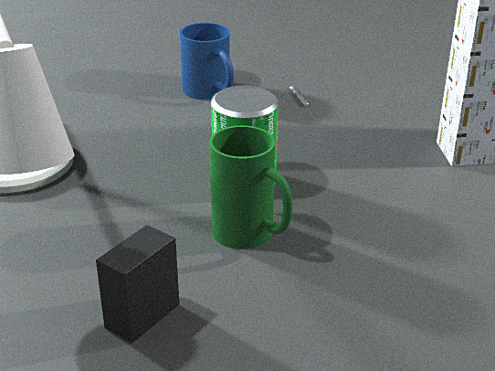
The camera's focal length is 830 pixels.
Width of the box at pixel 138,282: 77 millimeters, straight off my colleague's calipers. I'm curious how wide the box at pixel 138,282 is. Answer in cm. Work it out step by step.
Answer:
Actual size: about 7.7 cm (as stated)
So the width is 7.7 cm.
